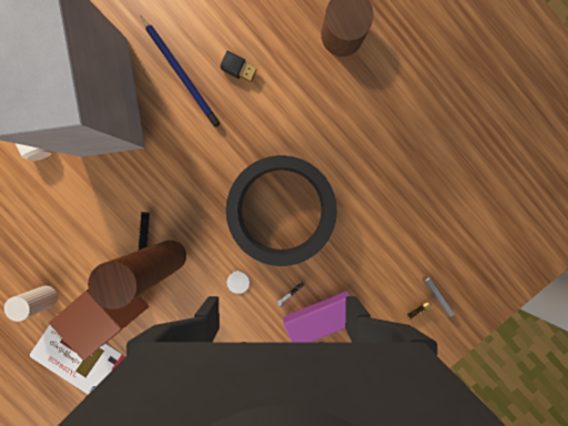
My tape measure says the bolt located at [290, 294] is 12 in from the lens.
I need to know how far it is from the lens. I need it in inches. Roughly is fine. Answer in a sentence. The depth of the bolt located at [290, 294] is 12 in.
